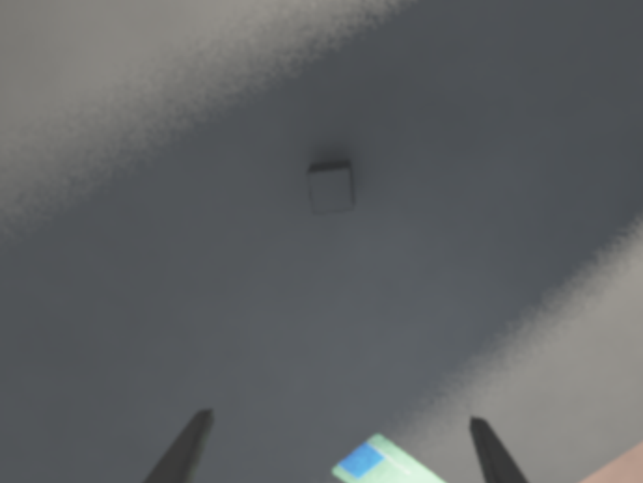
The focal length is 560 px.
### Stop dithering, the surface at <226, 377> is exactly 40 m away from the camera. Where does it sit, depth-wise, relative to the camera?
I think there's been a mix-up: it looks like 40.5 centimeters, not 40 m.

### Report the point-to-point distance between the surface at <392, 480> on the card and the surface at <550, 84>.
30.7 centimeters

